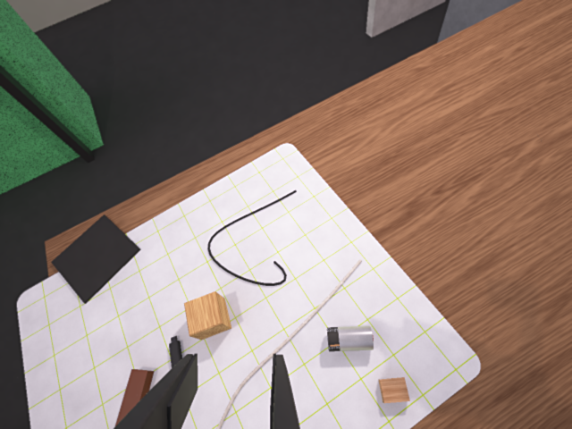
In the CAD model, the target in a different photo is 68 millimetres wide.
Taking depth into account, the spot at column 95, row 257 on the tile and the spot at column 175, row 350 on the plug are 204 millimetres apart.
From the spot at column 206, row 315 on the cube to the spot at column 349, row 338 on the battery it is 167 millimetres.
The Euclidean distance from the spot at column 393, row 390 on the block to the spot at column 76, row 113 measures 1673 millimetres.
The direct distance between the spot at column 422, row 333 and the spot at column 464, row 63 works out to 491 millimetres.
